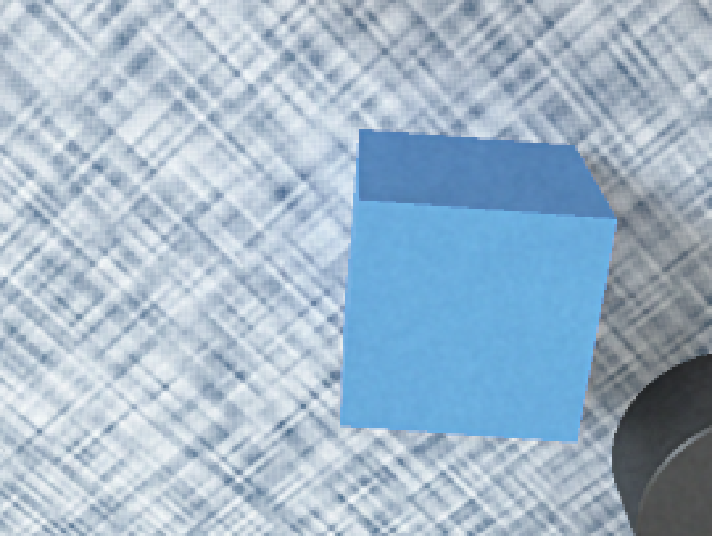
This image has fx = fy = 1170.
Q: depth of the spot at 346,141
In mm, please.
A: 180mm.
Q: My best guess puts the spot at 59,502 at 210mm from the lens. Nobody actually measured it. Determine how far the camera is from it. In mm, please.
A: The spot at 59,502 sits about 205mm away.
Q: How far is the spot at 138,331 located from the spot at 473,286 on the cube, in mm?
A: About 65mm apart.
